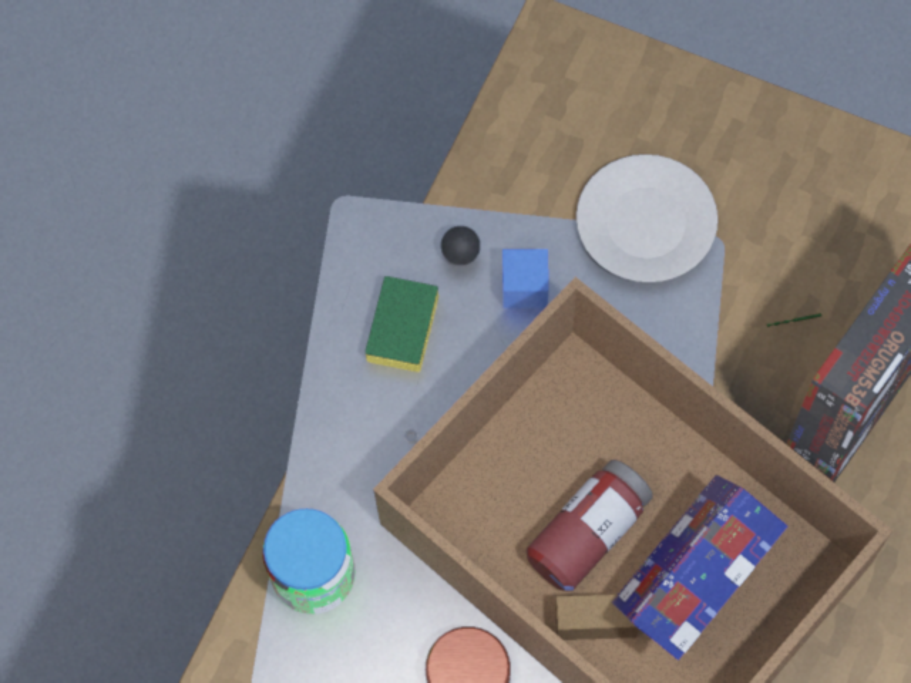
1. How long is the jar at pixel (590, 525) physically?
About 0.14 m, I think.
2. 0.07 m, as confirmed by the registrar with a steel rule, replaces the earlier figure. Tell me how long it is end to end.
0.07 m.
